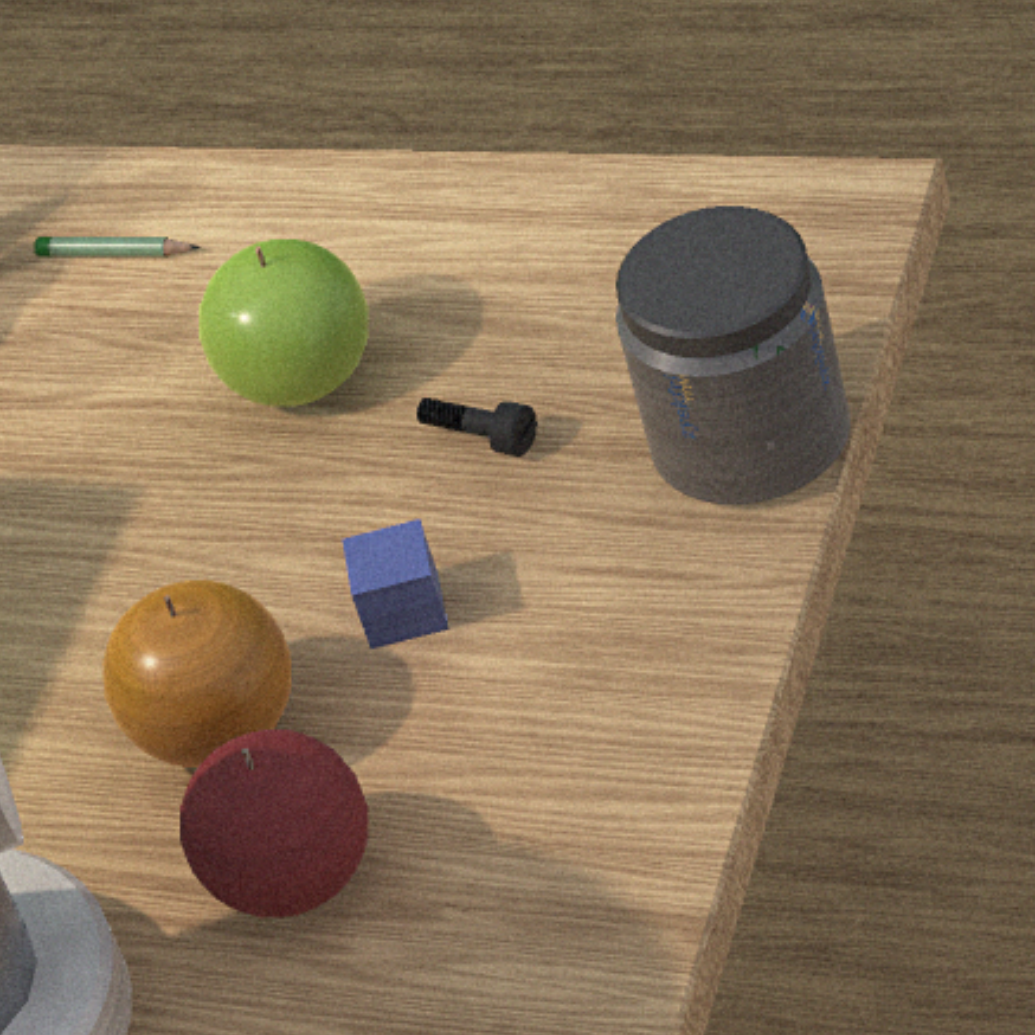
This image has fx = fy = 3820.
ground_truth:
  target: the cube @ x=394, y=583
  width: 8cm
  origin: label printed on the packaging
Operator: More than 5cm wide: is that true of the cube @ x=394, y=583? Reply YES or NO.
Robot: YES
